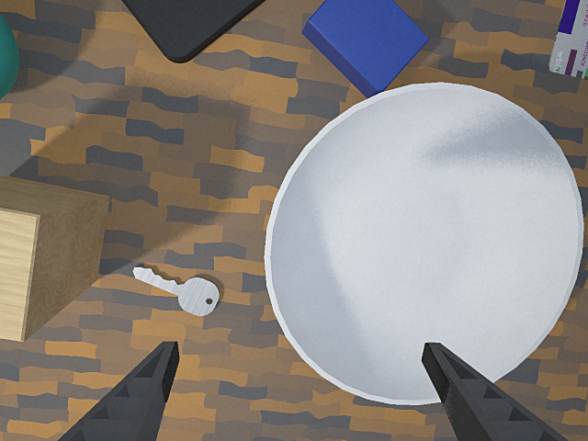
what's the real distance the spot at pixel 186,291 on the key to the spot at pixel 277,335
6.3 centimetres
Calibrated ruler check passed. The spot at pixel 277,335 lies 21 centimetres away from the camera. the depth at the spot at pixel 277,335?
21 centimetres
